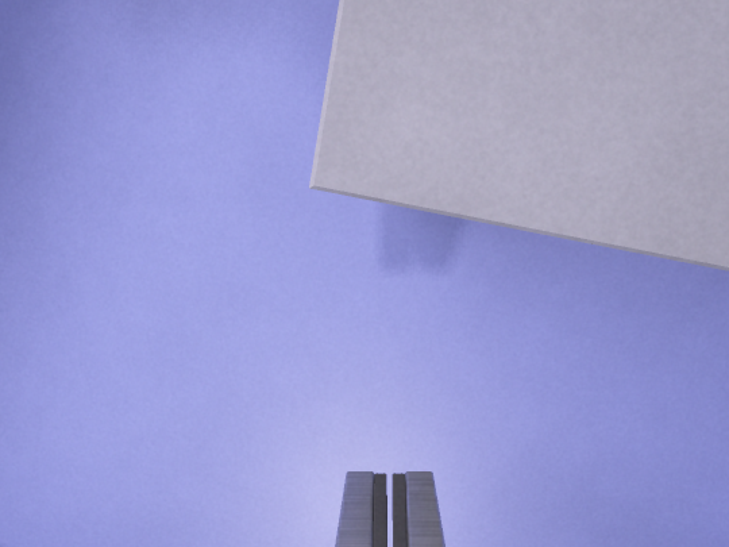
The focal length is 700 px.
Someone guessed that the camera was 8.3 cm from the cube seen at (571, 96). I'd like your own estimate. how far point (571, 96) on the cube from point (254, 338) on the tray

Between point (571, 96) on the cube and point (254, 338) on the tray, the distance is 8.6 cm.

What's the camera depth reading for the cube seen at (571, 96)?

The range from the camera to the cube seen at (571, 96) is 7.7 cm.

